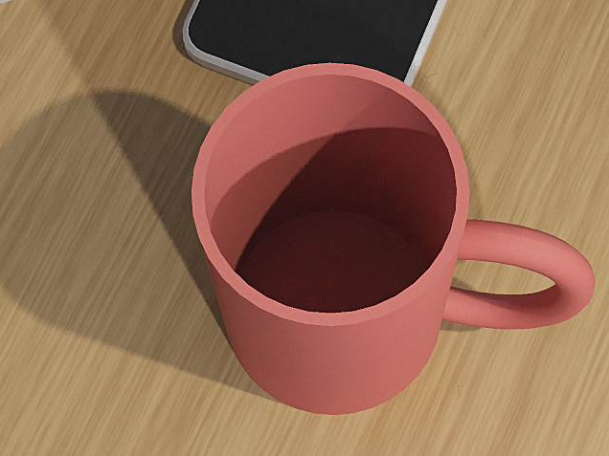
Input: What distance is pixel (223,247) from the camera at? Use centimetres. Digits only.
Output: 42.6
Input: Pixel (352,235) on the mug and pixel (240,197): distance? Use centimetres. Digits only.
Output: 6
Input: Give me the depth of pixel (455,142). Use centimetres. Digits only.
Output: 37.2
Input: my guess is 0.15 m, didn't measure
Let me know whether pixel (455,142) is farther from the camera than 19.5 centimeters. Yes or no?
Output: Yes
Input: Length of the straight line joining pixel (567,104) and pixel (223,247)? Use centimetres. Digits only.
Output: 13
